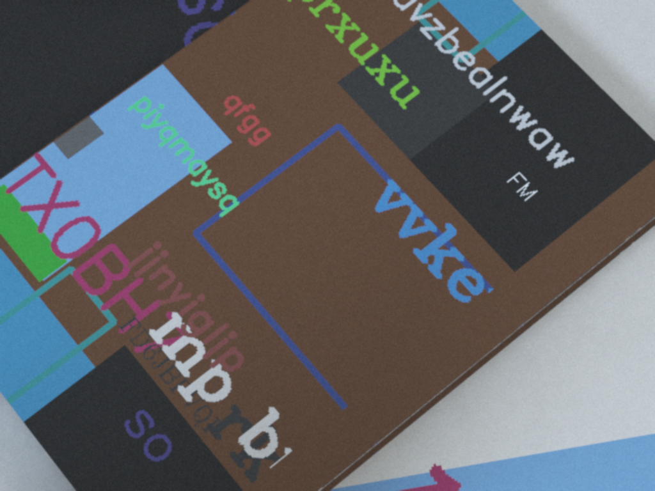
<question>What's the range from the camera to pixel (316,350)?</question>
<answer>40.8 cm</answer>
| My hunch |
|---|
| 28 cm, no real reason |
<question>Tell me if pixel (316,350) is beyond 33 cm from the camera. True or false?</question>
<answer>True</answer>
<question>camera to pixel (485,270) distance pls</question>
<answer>41.6 cm</answer>
